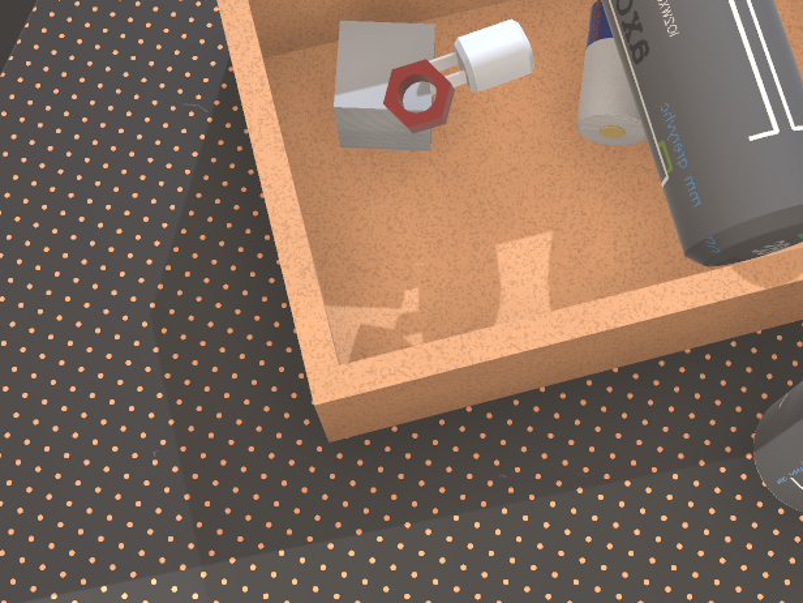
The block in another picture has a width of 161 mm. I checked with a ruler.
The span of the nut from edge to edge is 31 mm.
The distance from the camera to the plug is 518 mm.
